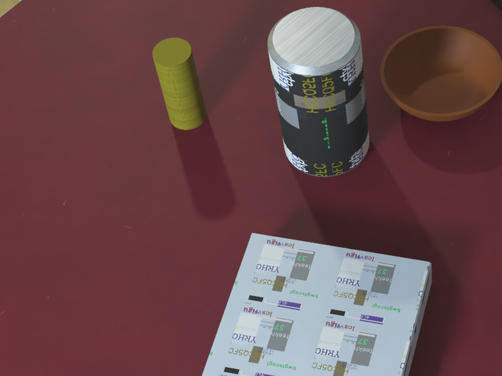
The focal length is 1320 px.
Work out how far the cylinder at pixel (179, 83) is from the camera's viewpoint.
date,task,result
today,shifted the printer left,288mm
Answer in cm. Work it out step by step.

Actual size ~ 2.8 cm
Opposite edges: (161, 88), (197, 79)
Size in the image = sqrt((197 - 161)**2 + (88 - 79)**2) = 37 px
Distance = focal length * actual size / size in the image = 1320 * 2.8 / 37 = 99.9 cm
